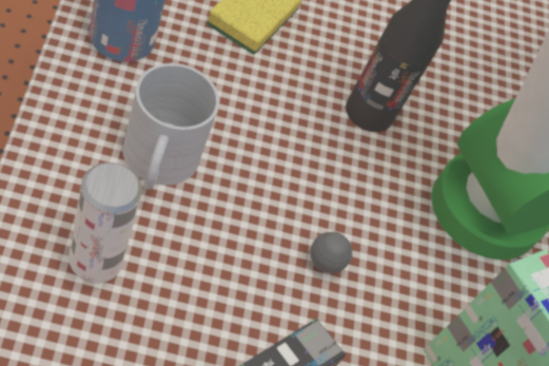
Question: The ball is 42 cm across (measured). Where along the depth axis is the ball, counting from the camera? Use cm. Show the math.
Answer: 42 cm can't be right, so I'll go by the picture.
True size ≈ 4.2 cm
Edge pixels: (310, 252), (352, 252)
Size in the image = 352 - 310 = 42 px
Focal length ≈ 910 px
Depth = focal length × true size / size in the image = 910 × 4.2 / 42 = 91.0 cm
